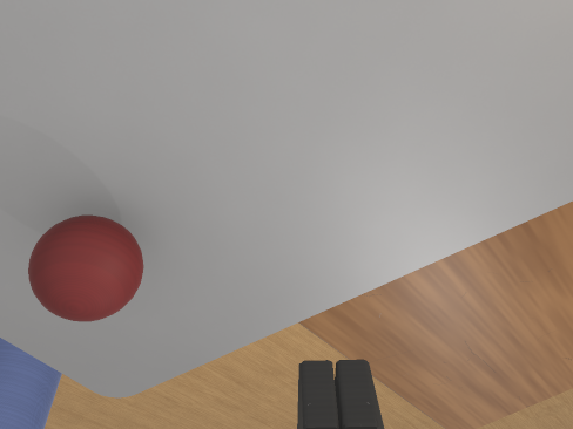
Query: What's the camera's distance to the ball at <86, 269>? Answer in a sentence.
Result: The ball at <86, 269> has a depth from the camera of 15.9 cm.
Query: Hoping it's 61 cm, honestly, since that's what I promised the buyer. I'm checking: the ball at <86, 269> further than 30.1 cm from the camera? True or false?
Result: False.
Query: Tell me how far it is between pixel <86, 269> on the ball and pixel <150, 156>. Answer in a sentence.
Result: Measured point to point, pixel <86, 269> on the ball and pixel <150, 156> are 4.6 cm apart.
